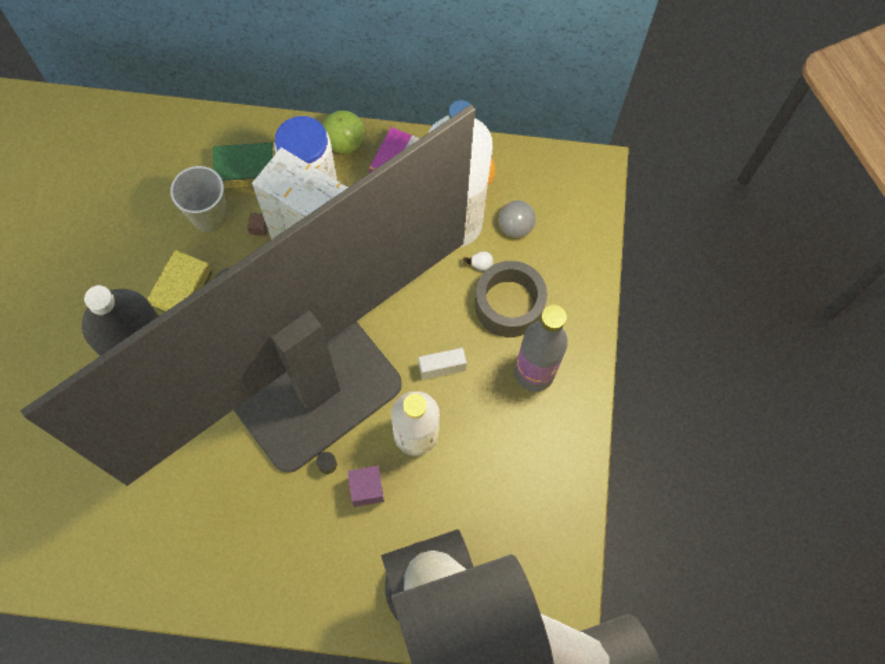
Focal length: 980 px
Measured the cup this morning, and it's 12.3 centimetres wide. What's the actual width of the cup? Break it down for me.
Physical size ≈ 12.3 cm (as stated)
Answer: 12.3 cm
